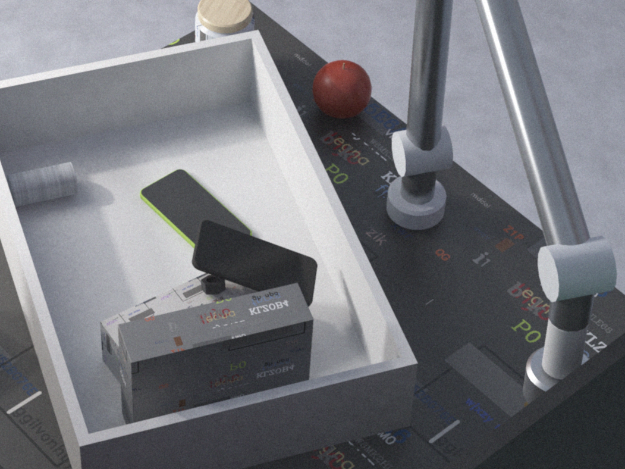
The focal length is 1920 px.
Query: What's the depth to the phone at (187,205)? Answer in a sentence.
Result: The z-distance from the camera to the phone at (187,205) is 2.52m.
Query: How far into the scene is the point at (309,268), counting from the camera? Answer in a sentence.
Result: The distance between the lens and the point at (309,268) is 2.37m.
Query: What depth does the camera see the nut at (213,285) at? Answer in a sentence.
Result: Seen from the camera, the nut at (213,285) lies at a depth of 2.31m.
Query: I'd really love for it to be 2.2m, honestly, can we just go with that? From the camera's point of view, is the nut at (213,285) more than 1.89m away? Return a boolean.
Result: true
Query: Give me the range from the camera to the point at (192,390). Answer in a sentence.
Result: The z-distance from the camera to the point at (192,390) is 2.21m.
